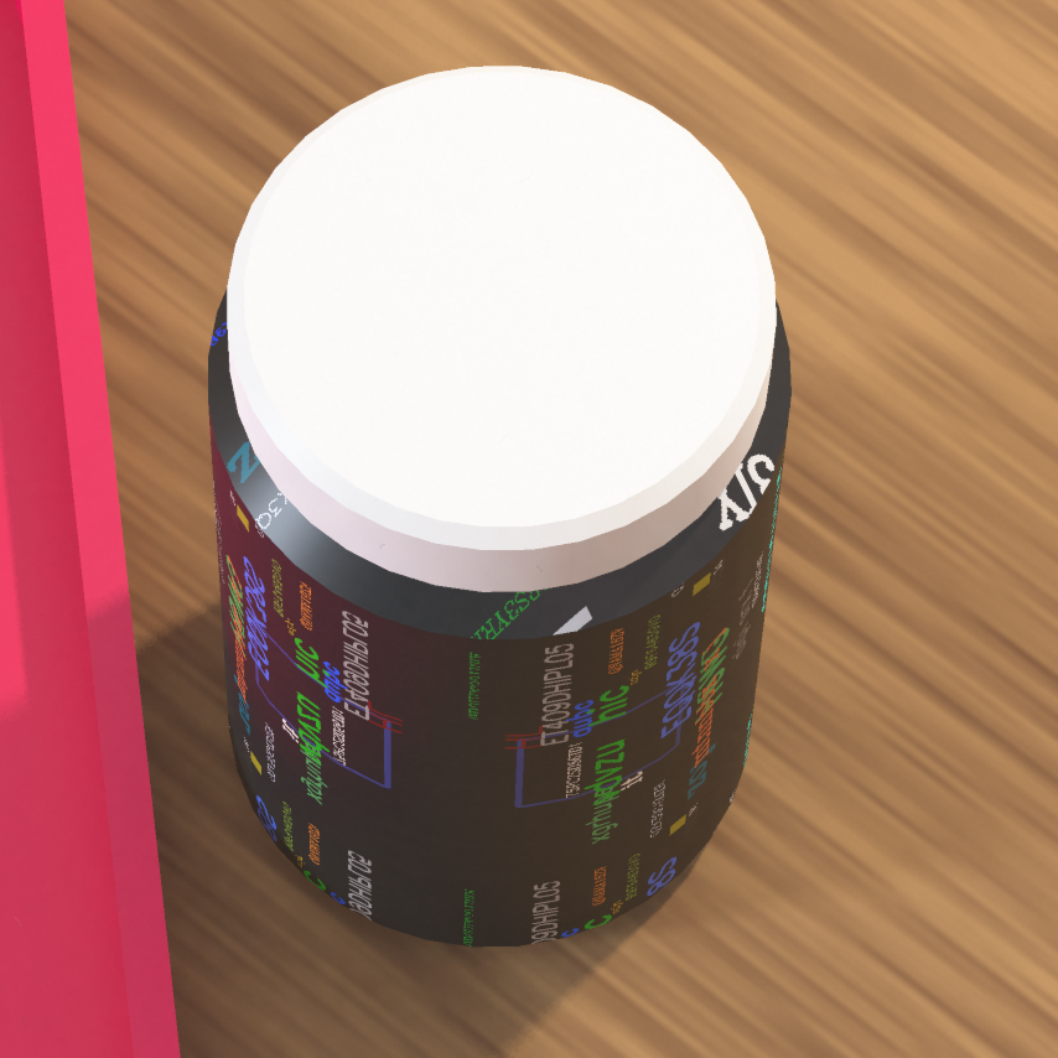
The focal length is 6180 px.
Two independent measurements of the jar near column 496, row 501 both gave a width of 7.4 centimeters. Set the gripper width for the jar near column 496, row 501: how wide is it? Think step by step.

Physical span = 7.4 cm (from the question)
So the width is 7.4 cm.
